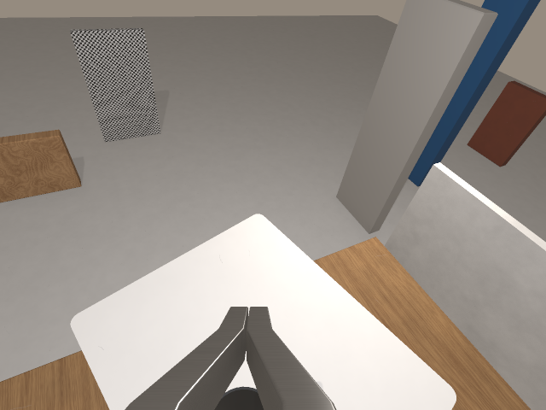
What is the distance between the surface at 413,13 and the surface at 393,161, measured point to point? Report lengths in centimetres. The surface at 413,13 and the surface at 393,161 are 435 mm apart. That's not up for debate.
43.5 centimetres.
